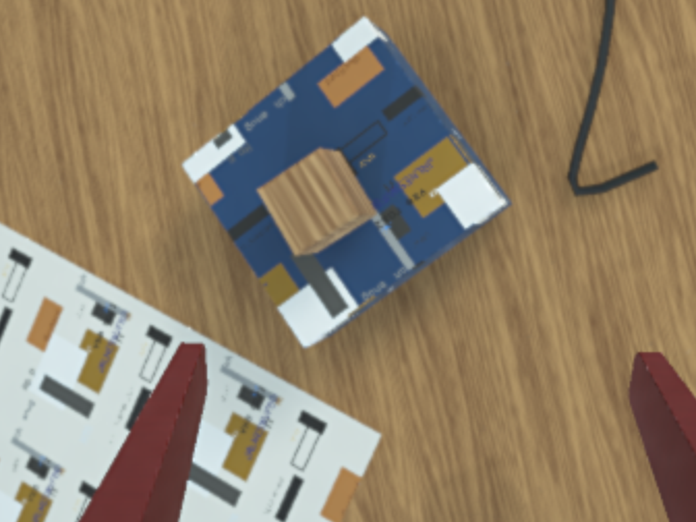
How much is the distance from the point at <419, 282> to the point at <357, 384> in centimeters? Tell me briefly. Roughly 6.2 centimeters.
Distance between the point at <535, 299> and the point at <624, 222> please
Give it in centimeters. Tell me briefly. Roughly 5.7 centimeters.
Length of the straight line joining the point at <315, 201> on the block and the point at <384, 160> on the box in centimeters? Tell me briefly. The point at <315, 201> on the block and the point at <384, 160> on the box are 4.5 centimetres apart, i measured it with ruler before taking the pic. It's 4.5 centimeters.
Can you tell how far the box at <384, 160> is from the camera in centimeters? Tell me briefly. 42.3 centimeters.
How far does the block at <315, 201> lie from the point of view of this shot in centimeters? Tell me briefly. Depth: 39.7 centimeters.
